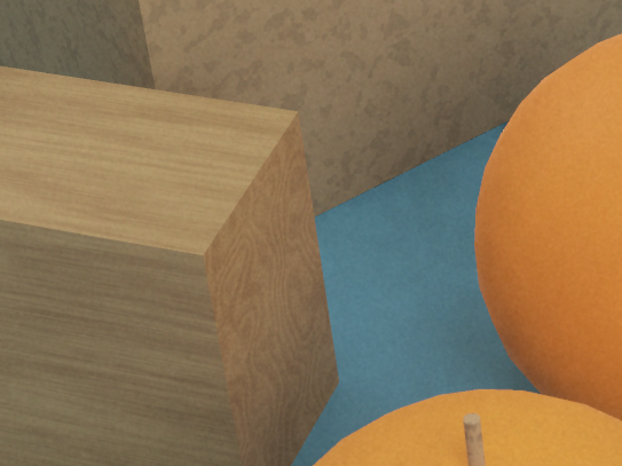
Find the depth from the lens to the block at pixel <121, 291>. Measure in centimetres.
48.3
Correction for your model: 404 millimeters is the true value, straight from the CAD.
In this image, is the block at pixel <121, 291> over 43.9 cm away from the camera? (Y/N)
N
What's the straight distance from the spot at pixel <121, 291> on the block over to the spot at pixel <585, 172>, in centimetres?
6.9
